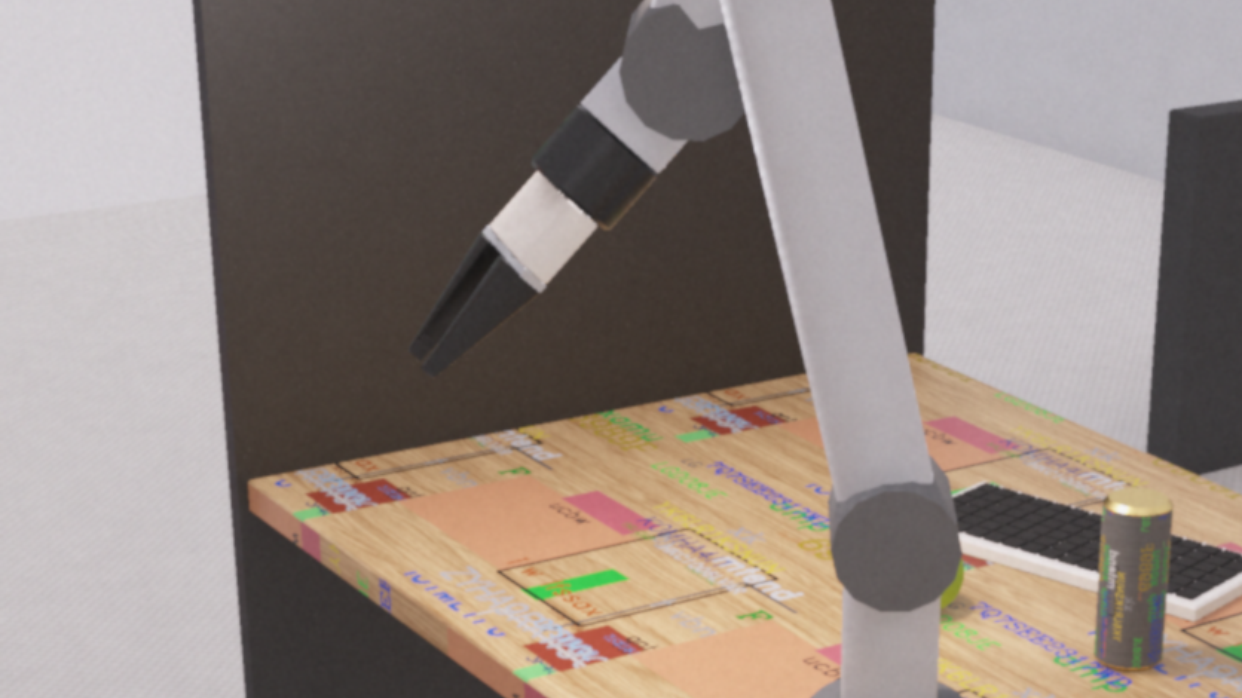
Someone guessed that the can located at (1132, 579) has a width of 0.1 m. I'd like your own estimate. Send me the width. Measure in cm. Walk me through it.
Depth ≈ 203.0 cm
Edge pixels: (1098, 577), (1167, 582)
Apparent span = √((1167 - 1098)² + (582 - 577)²) = 69 px
Focal length ≈ 2690 px
True span = depth × apparent span / focal length = 203.0 × 69 / 2690 = 5.2 cm
